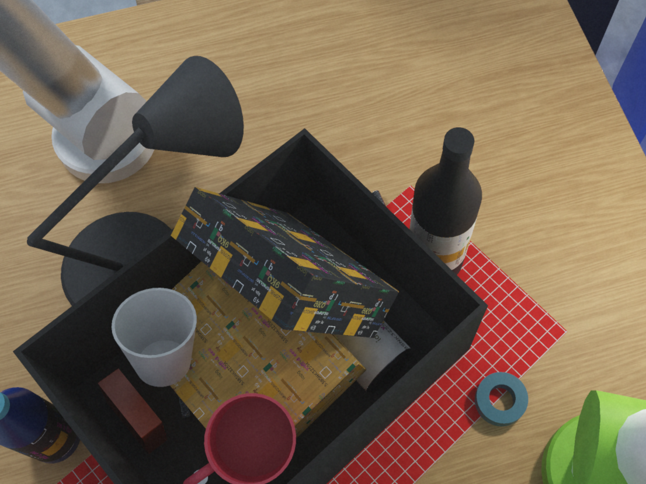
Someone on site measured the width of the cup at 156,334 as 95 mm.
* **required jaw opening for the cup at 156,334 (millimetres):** 95
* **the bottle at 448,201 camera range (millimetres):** 967
